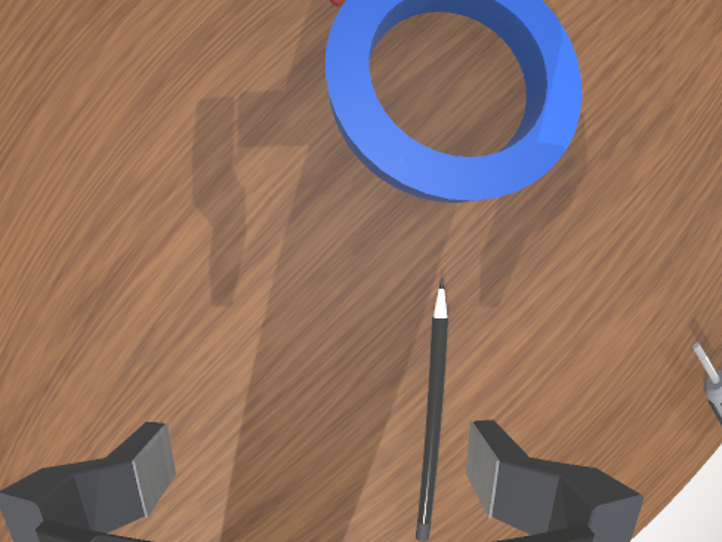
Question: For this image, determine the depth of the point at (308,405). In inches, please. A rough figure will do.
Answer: about 8 inches

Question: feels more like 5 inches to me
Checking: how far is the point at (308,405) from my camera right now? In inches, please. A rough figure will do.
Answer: about 8 inches

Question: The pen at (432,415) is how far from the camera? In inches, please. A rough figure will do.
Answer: about 8 inches

